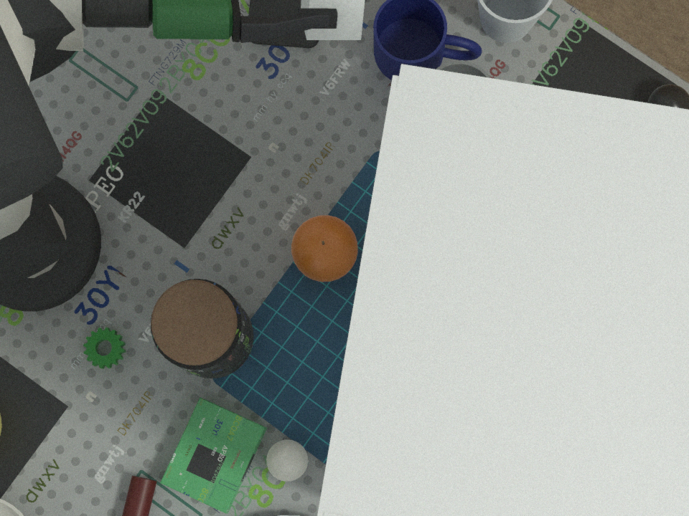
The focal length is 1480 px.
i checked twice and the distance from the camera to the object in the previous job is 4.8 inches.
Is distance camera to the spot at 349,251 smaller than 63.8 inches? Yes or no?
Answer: Yes
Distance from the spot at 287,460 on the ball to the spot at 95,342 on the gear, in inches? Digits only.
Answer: 8.8
